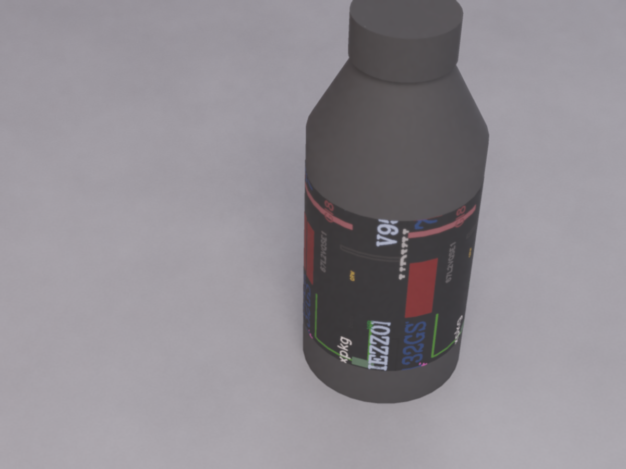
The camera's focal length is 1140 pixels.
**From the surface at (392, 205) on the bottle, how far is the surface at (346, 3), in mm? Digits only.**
275

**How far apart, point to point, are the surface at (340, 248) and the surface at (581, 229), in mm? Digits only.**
139

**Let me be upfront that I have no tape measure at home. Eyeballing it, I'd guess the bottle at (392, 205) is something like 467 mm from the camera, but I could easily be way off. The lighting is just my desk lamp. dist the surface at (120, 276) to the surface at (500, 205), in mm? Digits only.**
148

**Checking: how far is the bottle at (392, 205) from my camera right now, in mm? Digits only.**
308

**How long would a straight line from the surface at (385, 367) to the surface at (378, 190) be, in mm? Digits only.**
68

